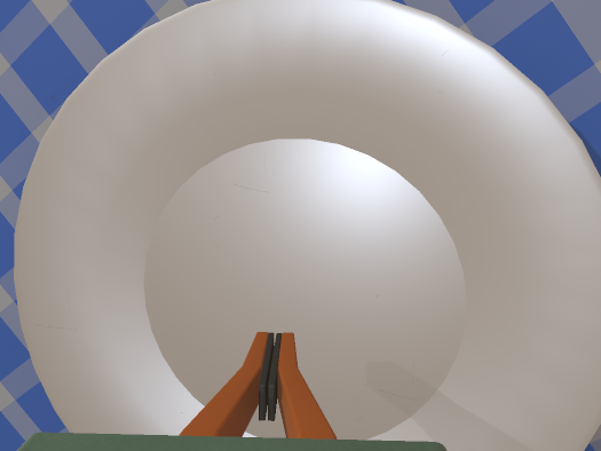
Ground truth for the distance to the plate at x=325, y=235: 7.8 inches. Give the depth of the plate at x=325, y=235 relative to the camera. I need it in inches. 7.8 inches
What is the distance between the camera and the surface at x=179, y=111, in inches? 7.5 inches
